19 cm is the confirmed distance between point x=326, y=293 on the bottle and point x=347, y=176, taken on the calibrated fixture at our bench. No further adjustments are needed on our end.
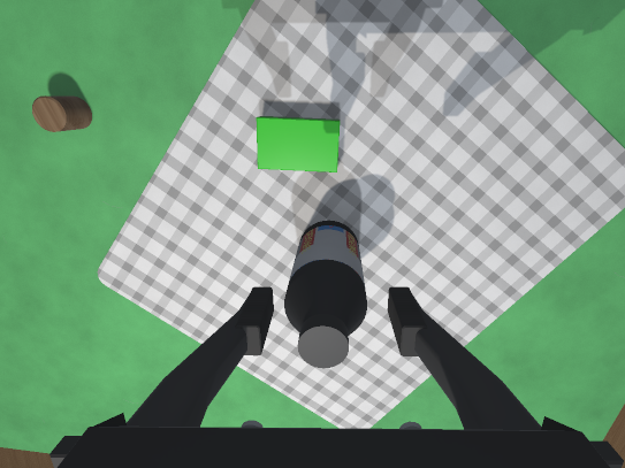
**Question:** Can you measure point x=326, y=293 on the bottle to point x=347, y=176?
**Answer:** 19 cm

